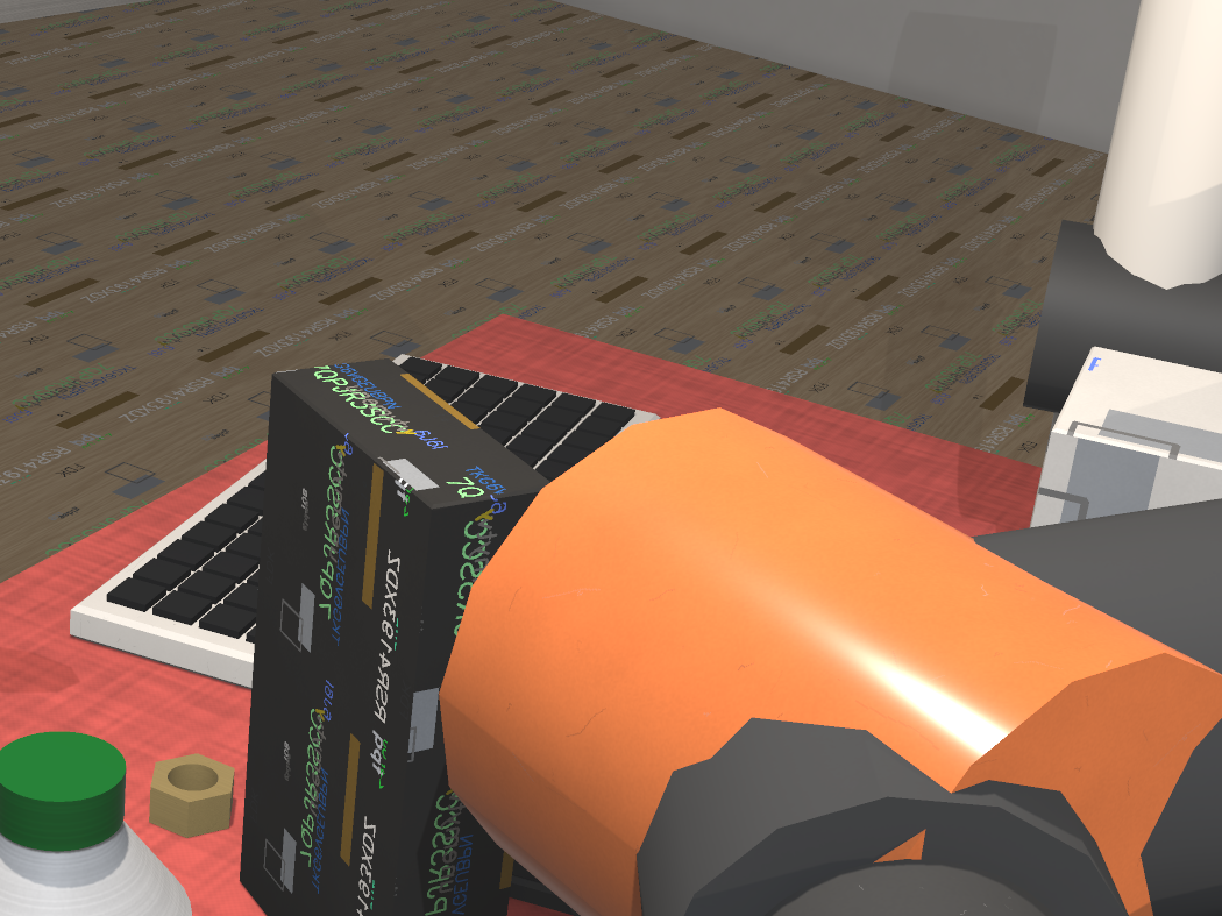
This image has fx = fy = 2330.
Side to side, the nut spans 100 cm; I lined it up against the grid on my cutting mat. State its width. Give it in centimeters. I think there's been a mix-up: it looks like 2.6 cm, not 100 cm.
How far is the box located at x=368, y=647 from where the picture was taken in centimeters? 62 cm
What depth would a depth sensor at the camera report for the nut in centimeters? 73.7 cm
